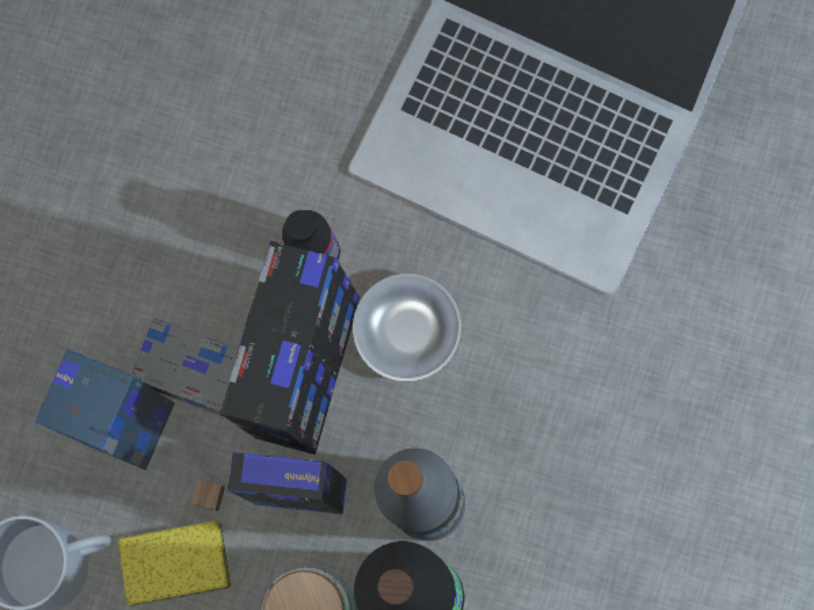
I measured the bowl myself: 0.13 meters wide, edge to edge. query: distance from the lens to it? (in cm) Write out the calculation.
True span = 13.0 cm (your figure)
Opposite edges: (353, 327), (460, 327)
Apparent span = 460 - 353 = 107 px
Focal length ≈ 2190 px
Distance from the camera = focal length · true span / apparent span = 2190 · 13.0 / 107 = 266.1 cm
